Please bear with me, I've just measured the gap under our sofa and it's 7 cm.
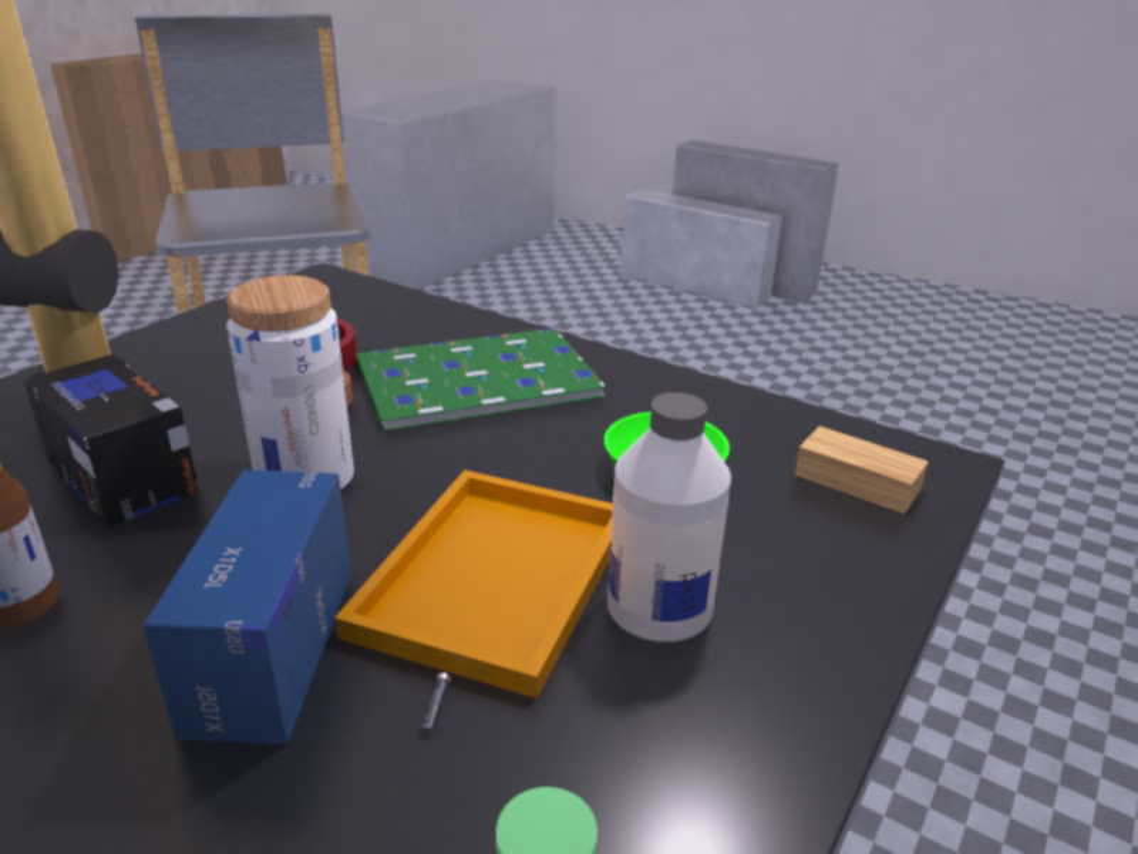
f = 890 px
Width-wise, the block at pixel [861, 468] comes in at 4 cm.
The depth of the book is 79 cm.
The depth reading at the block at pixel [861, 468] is 64 cm.
